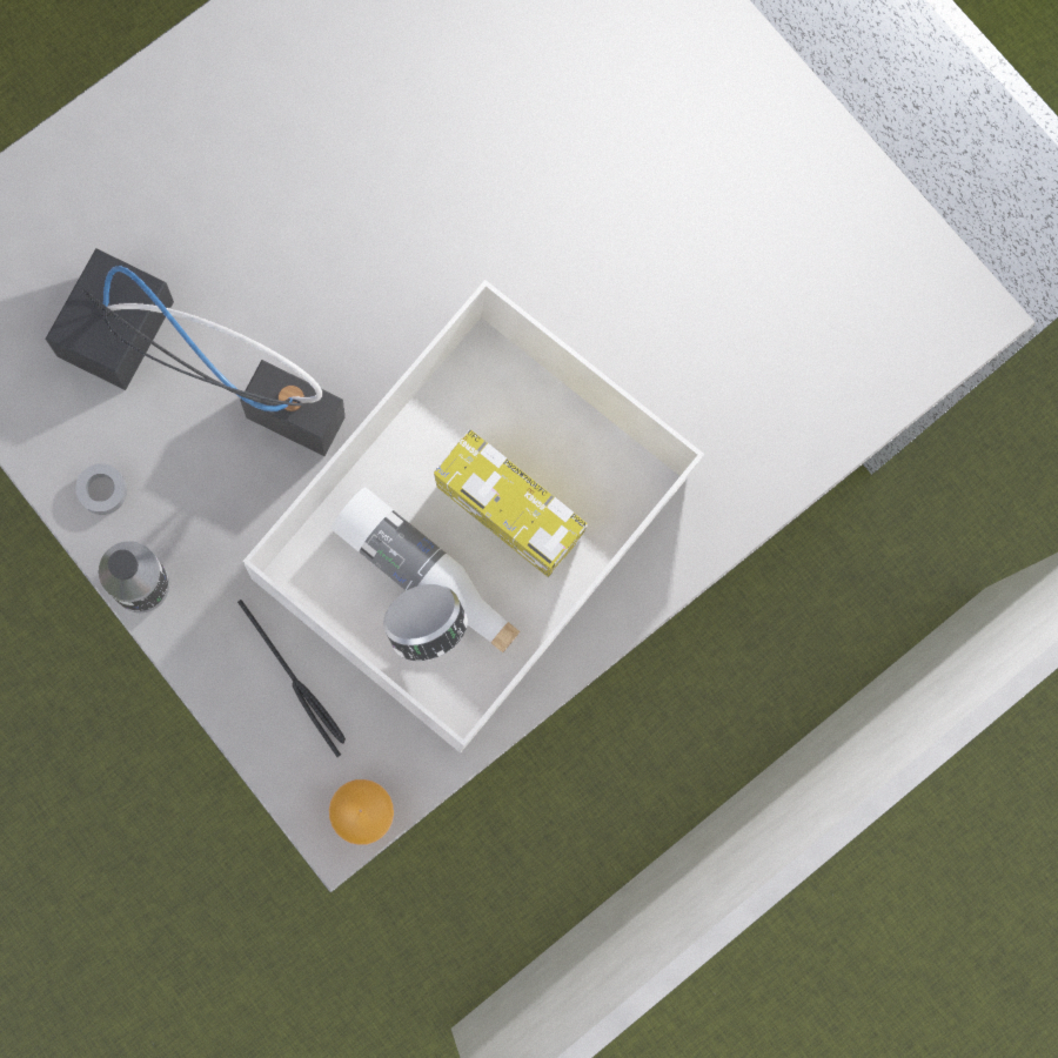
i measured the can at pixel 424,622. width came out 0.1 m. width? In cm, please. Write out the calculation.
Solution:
Actual span ~ 10.0 cm, as given
So the width is 10.0 cm.
